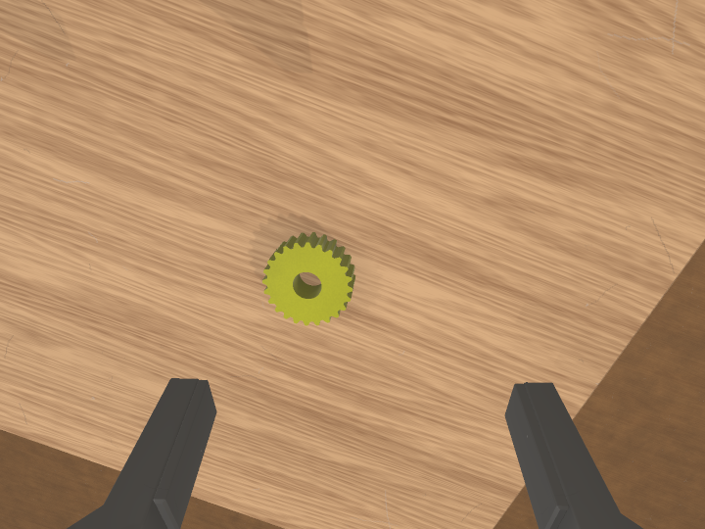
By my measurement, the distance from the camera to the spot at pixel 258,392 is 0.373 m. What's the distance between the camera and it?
0.373 m
